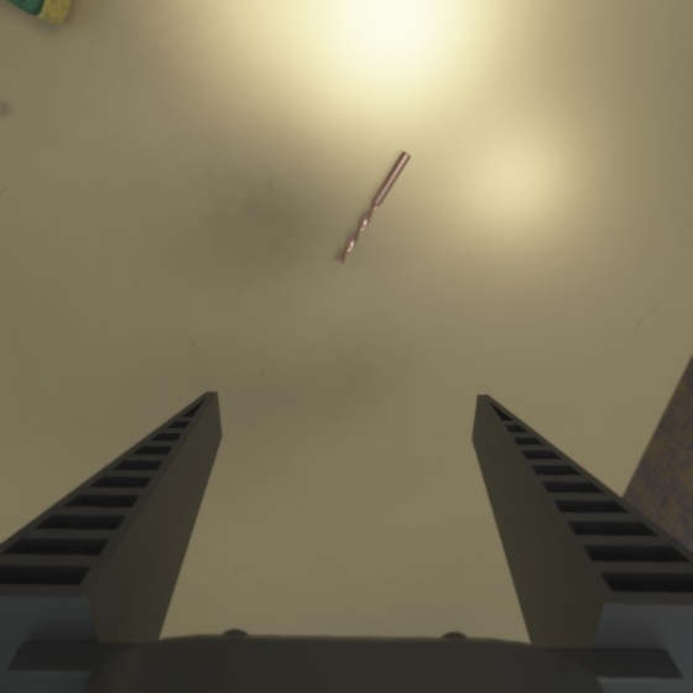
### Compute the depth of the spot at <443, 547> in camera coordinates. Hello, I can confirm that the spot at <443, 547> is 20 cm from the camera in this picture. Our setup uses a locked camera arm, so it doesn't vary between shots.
20 cm.

